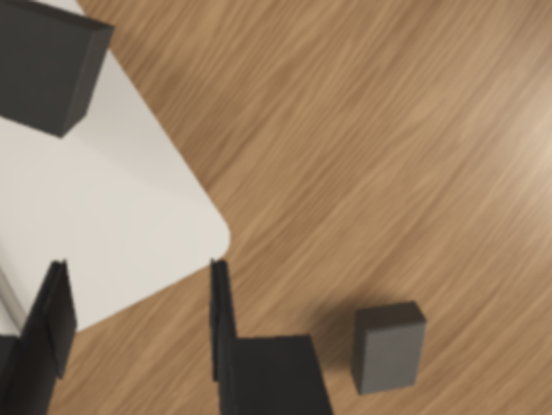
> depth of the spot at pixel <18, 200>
24cm
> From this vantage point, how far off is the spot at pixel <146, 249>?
26.2cm
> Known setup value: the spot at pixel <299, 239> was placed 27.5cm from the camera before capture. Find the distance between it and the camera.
27.5cm
